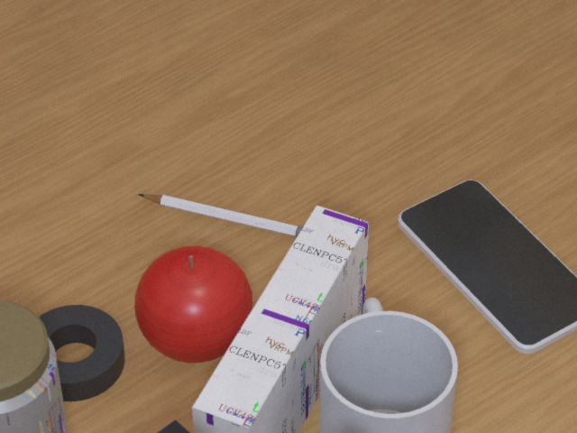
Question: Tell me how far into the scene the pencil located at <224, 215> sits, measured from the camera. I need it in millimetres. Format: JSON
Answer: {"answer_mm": 1204}

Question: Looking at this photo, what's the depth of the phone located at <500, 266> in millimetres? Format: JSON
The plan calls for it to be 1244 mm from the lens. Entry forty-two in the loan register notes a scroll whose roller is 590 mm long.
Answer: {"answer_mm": 1167}

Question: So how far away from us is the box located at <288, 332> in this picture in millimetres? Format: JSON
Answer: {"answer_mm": 1018}

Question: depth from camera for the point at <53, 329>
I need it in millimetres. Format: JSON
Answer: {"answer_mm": 1115}

